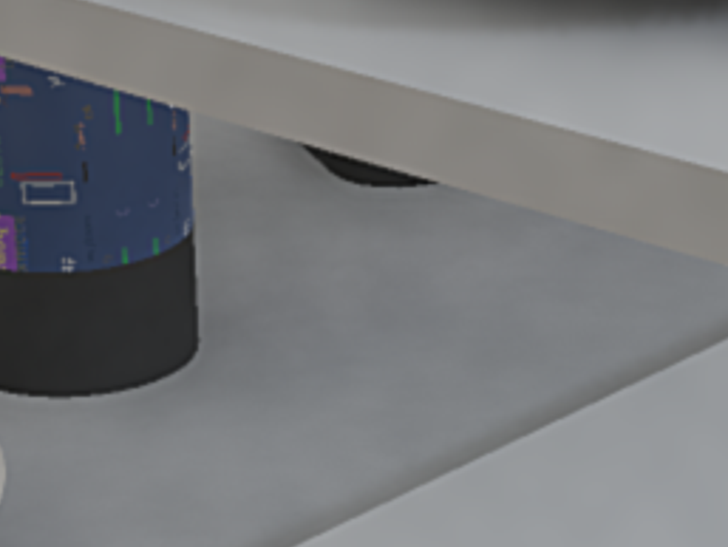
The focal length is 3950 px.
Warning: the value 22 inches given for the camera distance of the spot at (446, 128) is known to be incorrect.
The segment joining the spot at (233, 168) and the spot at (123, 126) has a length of 8.1 inches.
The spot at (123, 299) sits 45.6 inches from the camera.
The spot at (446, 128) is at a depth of 27.8 inches.
